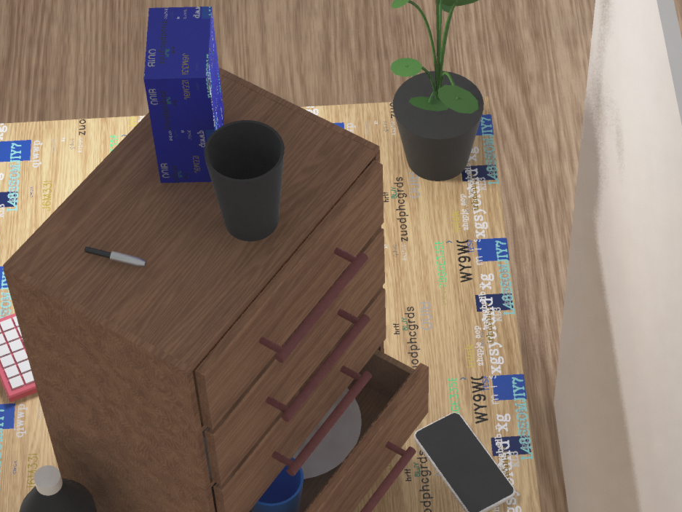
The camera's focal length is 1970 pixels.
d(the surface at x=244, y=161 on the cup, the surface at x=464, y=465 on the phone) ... 2.2 feet.
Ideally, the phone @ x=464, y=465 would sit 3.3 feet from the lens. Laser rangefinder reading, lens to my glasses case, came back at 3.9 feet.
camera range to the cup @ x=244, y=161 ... 6.8 feet.
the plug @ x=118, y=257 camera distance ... 6.7 feet.
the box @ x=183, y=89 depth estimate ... 6.6 feet.
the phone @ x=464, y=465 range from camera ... 8.4 feet.
